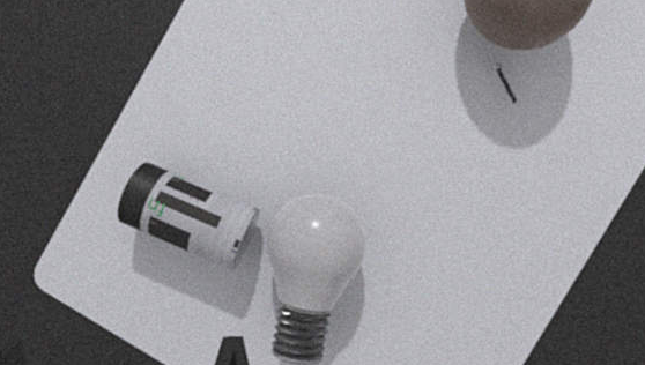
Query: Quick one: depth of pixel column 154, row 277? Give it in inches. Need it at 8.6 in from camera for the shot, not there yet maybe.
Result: Looks like 11.5 in.
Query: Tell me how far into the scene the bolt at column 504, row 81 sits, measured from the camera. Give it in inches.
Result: Somewhere near 11.2 in.
